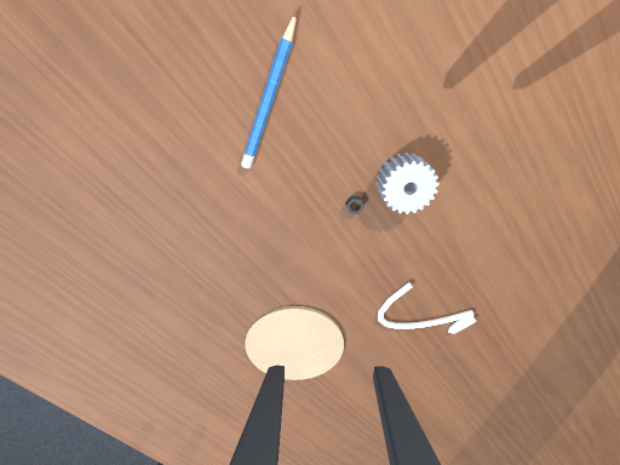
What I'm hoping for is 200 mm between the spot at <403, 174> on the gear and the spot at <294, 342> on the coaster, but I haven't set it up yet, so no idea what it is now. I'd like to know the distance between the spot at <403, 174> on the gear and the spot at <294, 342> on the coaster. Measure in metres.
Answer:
0.202 m
